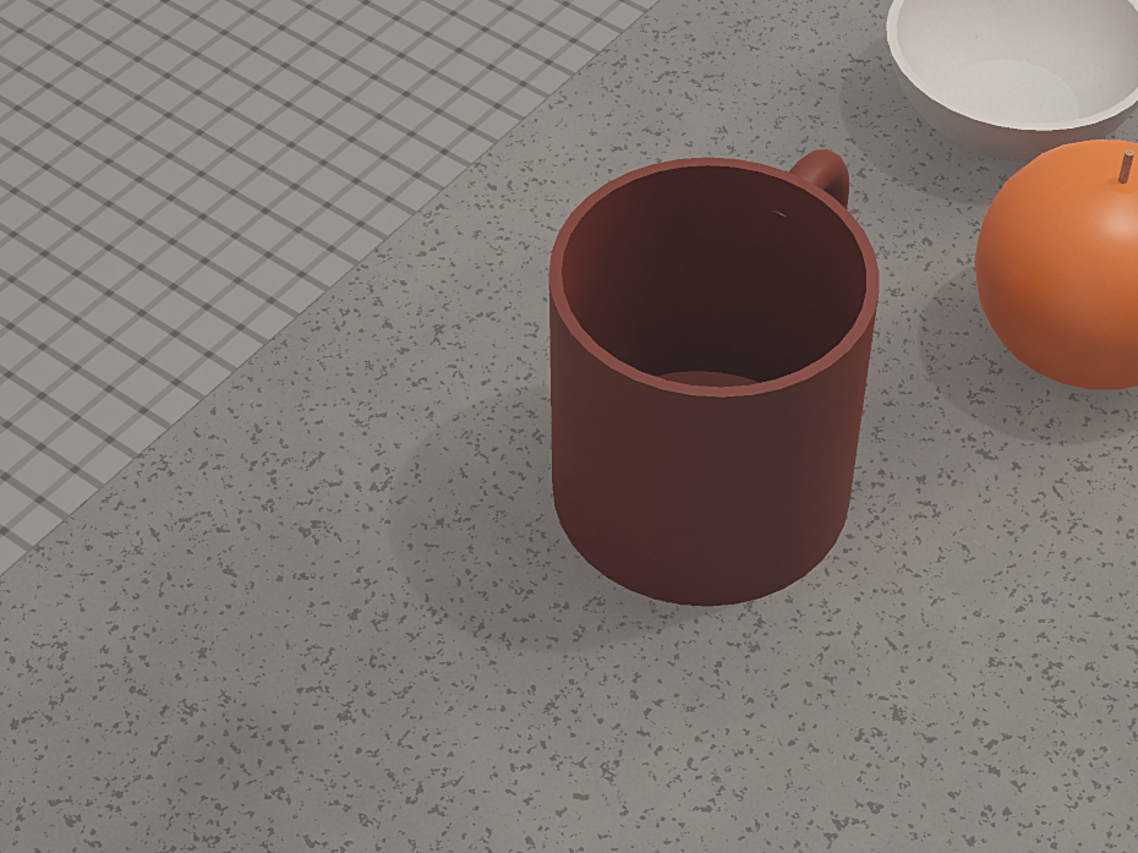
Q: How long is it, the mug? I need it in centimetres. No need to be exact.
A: 11
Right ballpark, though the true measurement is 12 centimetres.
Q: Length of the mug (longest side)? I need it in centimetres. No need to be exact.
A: 12
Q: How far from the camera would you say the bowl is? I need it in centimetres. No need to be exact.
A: 78
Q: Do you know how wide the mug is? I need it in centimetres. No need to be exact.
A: 8
